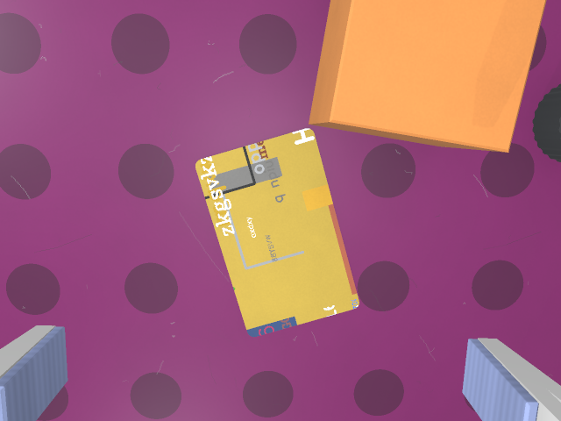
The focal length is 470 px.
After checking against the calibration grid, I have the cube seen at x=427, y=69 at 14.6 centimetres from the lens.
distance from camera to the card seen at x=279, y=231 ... 21.1 centimetres
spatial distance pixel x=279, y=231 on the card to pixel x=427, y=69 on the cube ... 9.6 centimetres
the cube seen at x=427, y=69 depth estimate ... 14.6 centimetres
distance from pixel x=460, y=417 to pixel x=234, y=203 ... 15.3 centimetres
